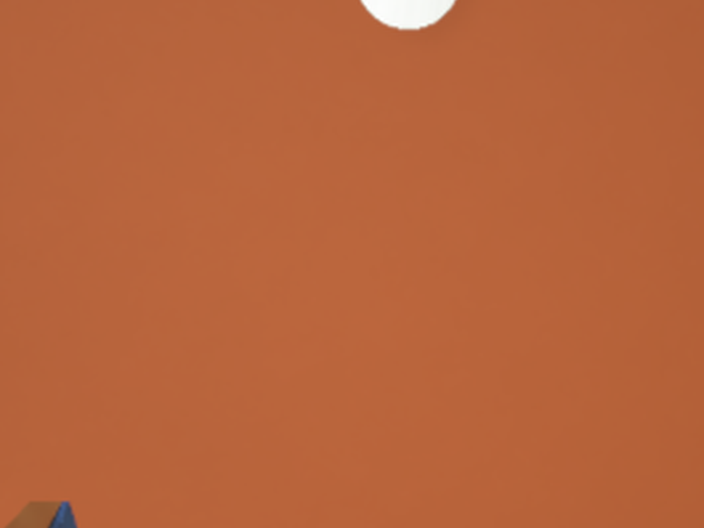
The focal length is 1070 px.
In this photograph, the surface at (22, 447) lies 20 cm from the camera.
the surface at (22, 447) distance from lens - 20 cm
